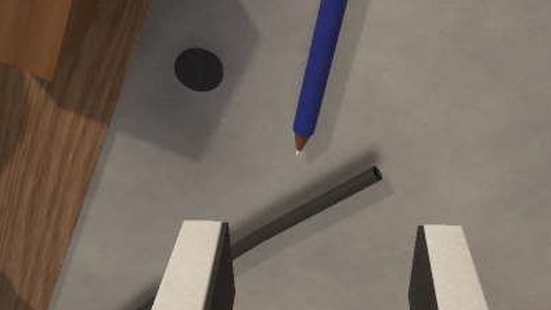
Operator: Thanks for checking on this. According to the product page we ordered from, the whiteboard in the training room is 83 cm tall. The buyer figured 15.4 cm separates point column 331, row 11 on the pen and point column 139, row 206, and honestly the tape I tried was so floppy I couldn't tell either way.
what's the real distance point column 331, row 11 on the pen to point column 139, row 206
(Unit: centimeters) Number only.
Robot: 13.4
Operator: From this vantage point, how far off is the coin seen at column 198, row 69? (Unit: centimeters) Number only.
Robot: 22.4
